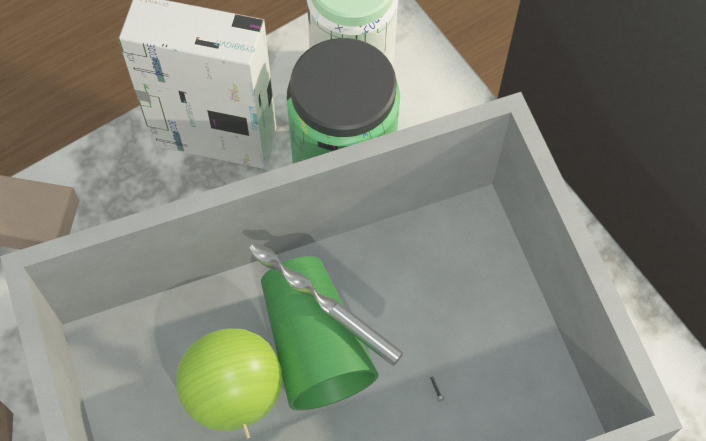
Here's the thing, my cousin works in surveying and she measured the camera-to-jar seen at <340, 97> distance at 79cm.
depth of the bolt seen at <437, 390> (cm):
84
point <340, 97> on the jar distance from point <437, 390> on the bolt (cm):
22
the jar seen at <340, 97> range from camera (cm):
79
